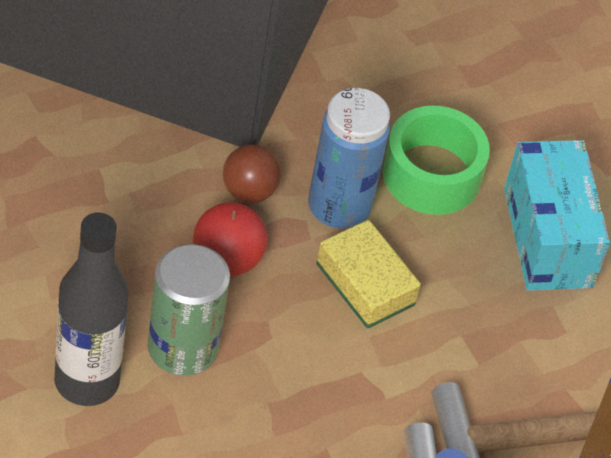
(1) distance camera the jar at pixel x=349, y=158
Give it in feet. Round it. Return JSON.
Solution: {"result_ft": 7}
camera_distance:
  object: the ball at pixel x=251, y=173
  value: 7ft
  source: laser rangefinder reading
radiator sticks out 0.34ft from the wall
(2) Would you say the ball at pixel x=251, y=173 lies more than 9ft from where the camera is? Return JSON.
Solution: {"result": false}
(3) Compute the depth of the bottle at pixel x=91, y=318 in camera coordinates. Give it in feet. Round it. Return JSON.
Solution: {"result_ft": 6}
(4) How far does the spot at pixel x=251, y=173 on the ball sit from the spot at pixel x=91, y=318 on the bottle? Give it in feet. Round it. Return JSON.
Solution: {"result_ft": 1}
